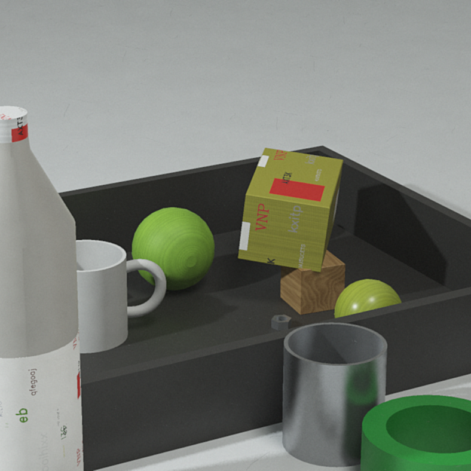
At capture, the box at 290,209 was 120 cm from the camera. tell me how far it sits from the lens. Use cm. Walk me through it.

Depth ≈ 120.0 cm (given)
Answer: 120.0 cm
